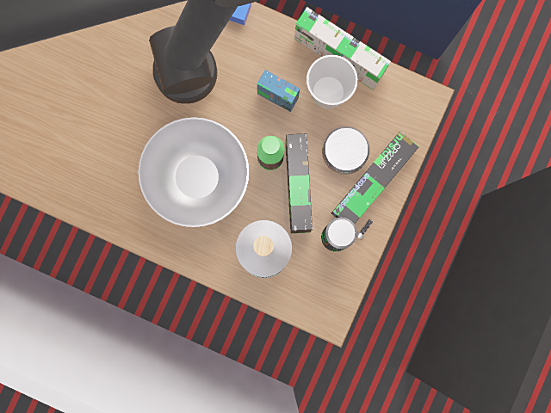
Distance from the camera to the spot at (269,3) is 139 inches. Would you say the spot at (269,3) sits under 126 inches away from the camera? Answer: no
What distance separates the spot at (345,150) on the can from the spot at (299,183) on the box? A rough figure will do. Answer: 7 inches
